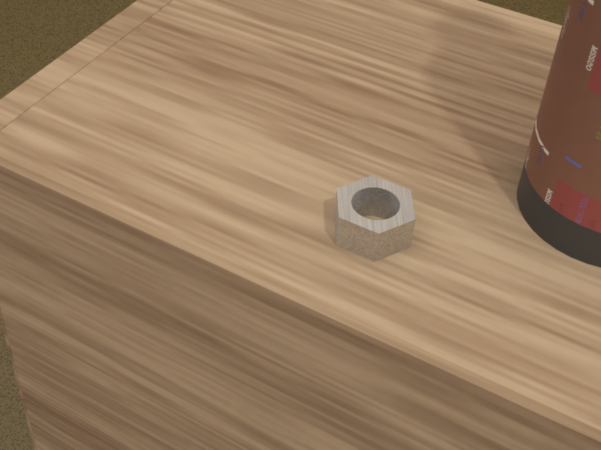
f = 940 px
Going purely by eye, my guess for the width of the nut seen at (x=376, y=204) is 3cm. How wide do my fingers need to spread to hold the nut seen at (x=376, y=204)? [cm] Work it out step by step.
Depth: about 31.5 cm
Opposite edges: (334, 214), (414, 222)
Size in pixels = sqrt((414 - 334)^2 + (222 - 214)^2) = 80 px
Actual size = depth * size in pixels / focal length = 31.5 * 80 / 940 = 2.7 cm
